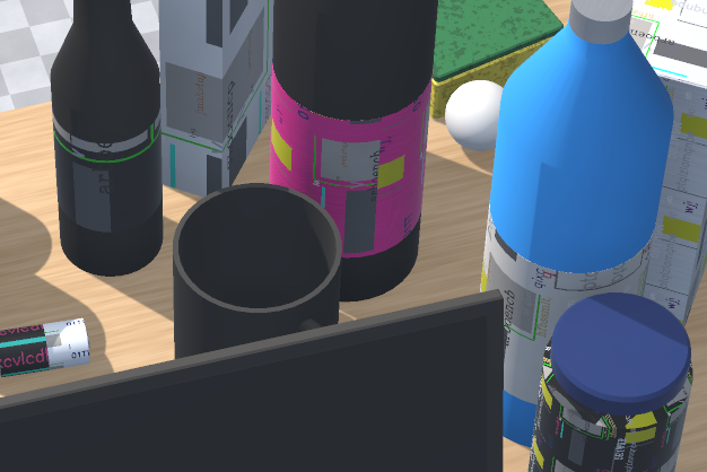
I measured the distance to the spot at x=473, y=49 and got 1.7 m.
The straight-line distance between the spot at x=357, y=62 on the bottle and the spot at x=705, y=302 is 0.28 m.
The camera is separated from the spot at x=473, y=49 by 1.7 m.
